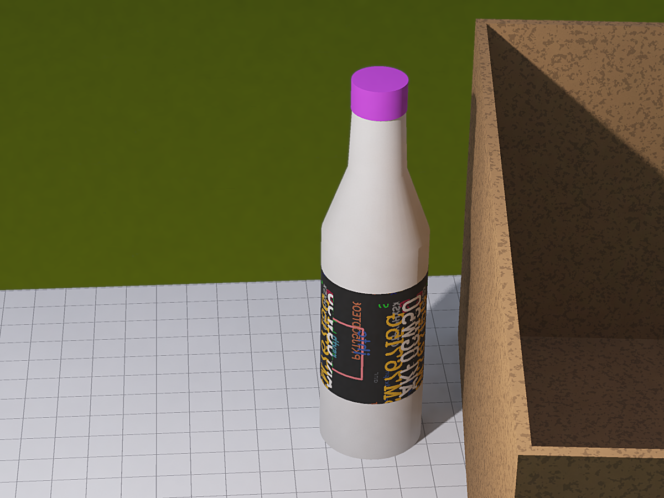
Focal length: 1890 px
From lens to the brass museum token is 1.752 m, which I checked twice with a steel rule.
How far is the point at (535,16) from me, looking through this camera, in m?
3.584
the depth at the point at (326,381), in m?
1.081
